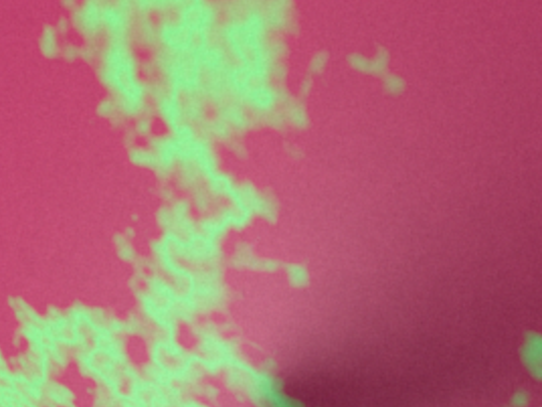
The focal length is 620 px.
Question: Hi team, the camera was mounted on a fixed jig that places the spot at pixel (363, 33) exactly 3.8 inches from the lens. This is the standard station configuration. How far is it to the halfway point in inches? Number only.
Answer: 1.9

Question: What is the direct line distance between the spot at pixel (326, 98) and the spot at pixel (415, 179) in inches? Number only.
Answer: 0.8

